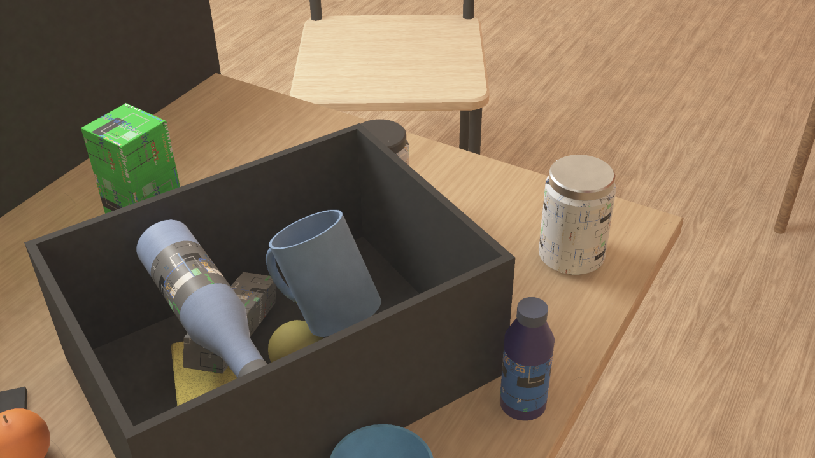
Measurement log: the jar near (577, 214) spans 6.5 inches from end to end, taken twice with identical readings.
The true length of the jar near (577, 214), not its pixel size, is 6.5 inches.
